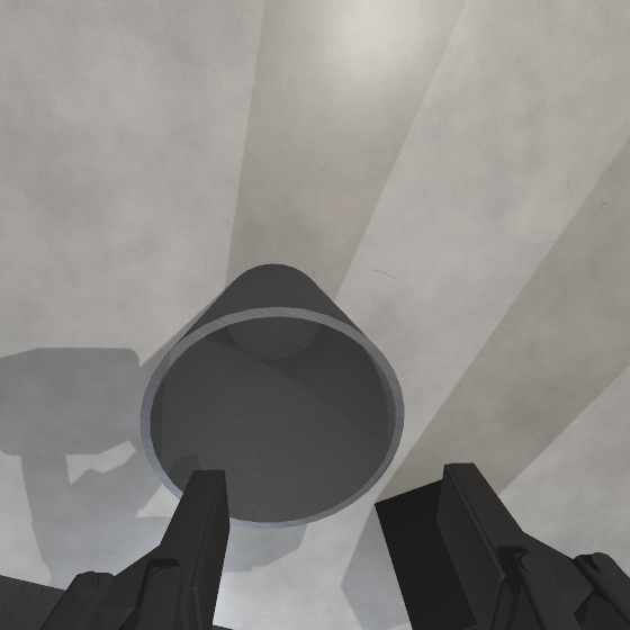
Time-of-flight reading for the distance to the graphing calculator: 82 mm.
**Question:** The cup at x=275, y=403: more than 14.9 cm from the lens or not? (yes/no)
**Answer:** Yes

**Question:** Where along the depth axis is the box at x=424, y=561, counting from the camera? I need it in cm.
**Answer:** ~24.3 cm

